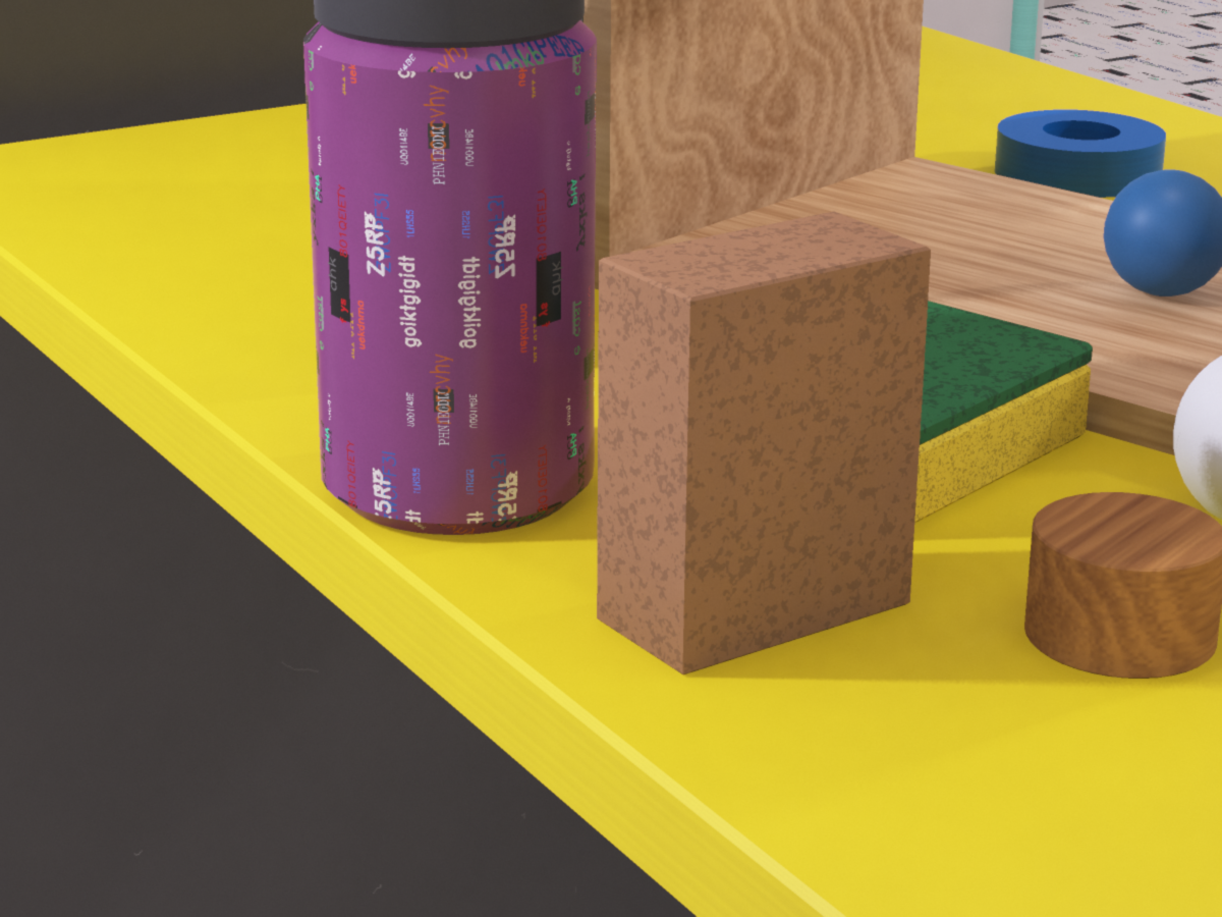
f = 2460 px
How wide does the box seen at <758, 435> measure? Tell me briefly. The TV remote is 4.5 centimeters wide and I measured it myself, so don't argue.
Just about 8.3 centimeters.

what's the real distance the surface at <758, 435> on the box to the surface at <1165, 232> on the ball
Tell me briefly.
About 27.6 centimeters.

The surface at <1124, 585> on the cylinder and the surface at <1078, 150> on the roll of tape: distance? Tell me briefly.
I'd say 43 centimeters.

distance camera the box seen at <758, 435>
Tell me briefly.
Looks like 59.4 centimeters.

